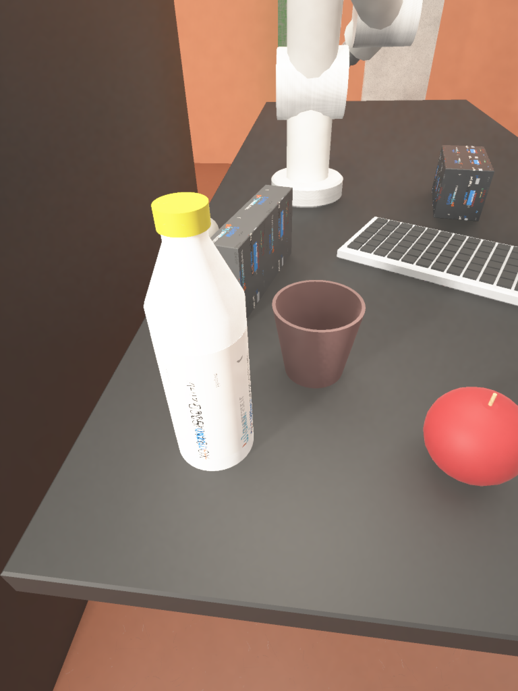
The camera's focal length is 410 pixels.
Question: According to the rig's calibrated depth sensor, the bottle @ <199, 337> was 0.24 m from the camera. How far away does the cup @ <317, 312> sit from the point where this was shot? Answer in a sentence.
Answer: The cup @ <317, 312> sits 0.408 m from the camera.

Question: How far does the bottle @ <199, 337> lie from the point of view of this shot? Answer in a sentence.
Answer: The z-distance from the camera to the bottle @ <199, 337> is 0.24 m.

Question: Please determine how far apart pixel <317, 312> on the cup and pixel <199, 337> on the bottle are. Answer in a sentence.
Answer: A string stretched from pixel <317, 312> on the cup to pixel <199, 337> on the bottle would measure 0.193 m.

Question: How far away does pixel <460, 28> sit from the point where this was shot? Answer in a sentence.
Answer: The camera sees pixel <460, 28> at a depth of 2.857 m.

